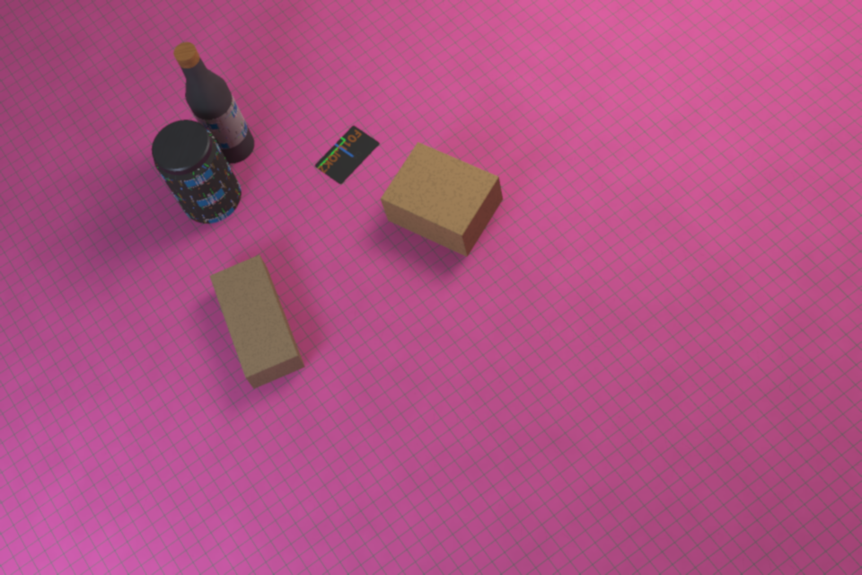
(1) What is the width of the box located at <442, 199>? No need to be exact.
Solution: 14cm.
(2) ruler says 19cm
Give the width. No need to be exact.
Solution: 19cm.
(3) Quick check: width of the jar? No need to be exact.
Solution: 11cm.
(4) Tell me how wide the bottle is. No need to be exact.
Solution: 8cm.
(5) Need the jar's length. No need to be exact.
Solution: 21cm.
